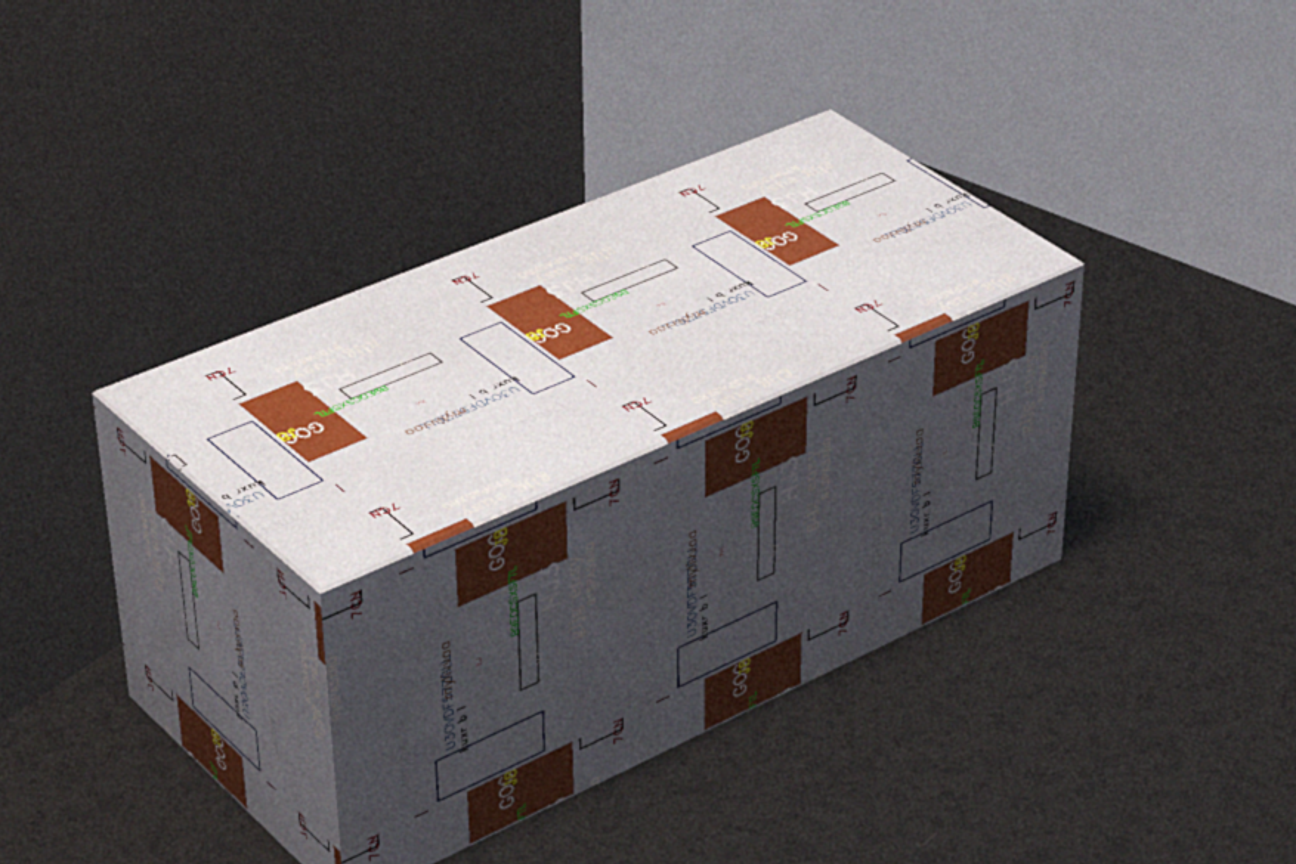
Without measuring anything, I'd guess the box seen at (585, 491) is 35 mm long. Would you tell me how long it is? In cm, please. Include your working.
Depth ≈ 89.0 cm
Edges: (128, 683), (1079, 319)
Size in the image = √((1079 - 128)² + (683 - 319)²) = 1018 px
Focal length ≈ 3470 px
Actual size = depth × size in the image / focal length = 89.0 × 1018 / 3470 = 26.1 cm
